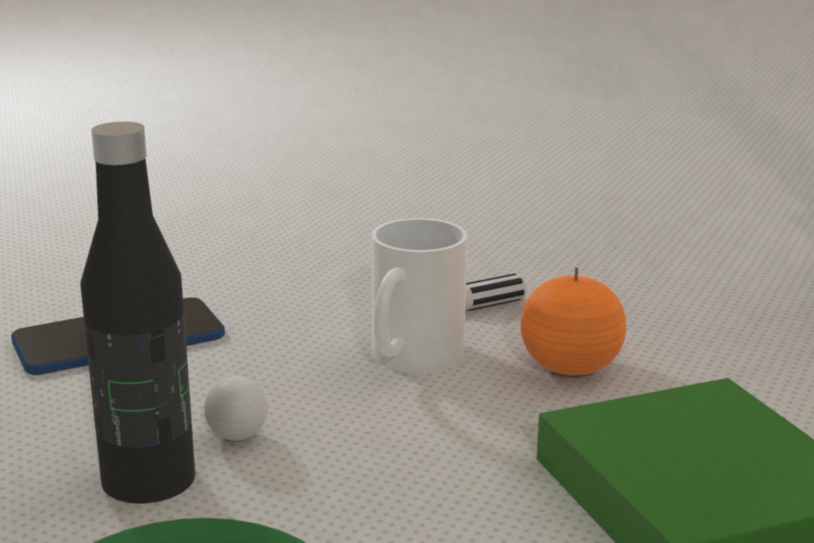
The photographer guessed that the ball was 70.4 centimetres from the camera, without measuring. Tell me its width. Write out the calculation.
Depth ≈ 80.1 cm
Edges: (213, 431), (258, 386)
Span in the image = √((258 − 213)² + (431 − 386)²) = 64 px
Focal length ≈ 1210 px
Real span = depth × span in the image ÷ focal length = 80.1 × 64 ÷ 1210 = 4.2 cm
